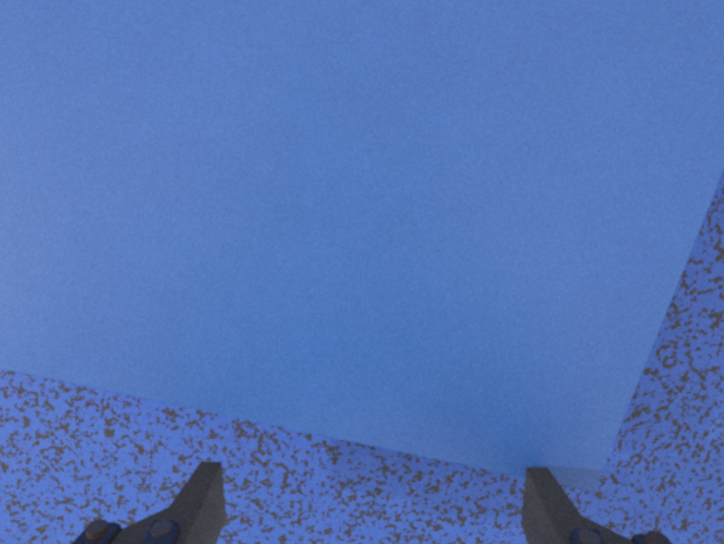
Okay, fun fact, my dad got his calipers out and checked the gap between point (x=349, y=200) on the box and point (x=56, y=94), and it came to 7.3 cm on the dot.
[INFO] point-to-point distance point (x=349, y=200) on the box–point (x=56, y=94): 7.3 cm.
